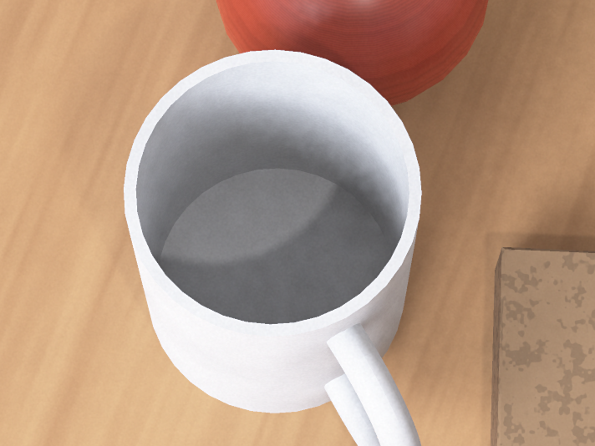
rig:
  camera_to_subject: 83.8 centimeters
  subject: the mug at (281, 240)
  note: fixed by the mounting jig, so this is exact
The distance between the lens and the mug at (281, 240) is 83.8 centimeters.
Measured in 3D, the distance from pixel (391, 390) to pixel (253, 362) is 4.7 centimeters.
